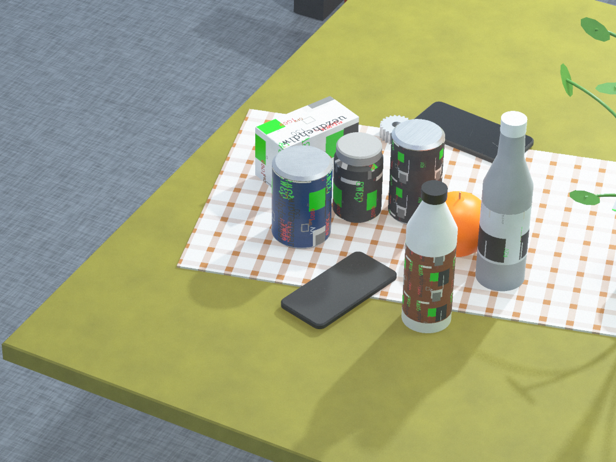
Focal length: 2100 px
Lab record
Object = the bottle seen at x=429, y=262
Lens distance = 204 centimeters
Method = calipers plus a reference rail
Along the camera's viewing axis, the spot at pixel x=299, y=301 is 212 centimeters out.
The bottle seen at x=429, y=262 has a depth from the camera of 204 centimeters.
